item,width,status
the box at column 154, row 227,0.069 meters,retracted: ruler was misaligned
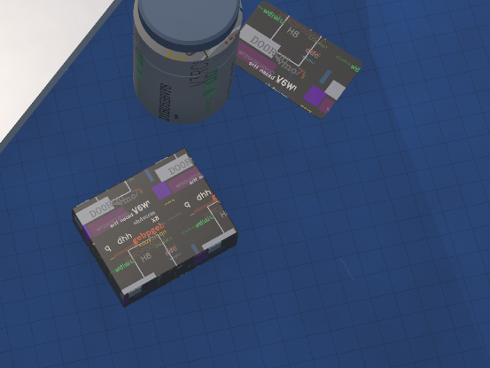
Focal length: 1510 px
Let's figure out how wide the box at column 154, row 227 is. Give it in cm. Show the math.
Distance from the camera ≈ 99.6 cm
Edges: (95, 259), (213, 193)
Span in the image = √((213 - 95)² + (259 - 193)²) = 135 px
True span = distance from the camera · span in the image / focal length = 99.6 · 135 / 1510 = 8.9 cm
